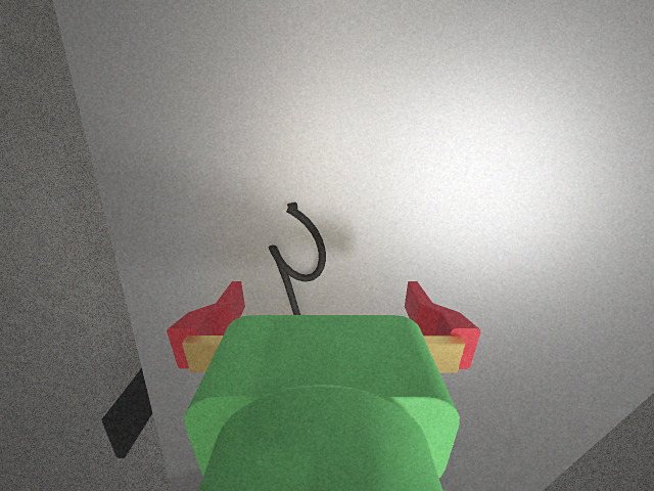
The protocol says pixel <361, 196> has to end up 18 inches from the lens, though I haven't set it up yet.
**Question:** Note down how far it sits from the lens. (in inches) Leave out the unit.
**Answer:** 8.5

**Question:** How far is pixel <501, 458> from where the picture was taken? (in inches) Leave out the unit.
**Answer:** 14.6

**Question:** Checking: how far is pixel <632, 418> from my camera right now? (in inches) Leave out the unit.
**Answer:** 49

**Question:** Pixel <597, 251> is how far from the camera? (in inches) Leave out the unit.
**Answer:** 8.8

